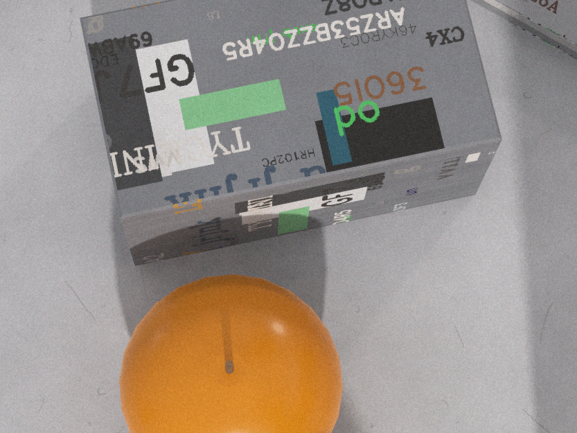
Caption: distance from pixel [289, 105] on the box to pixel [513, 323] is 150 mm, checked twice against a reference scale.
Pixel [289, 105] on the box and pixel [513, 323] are 150 mm apart.
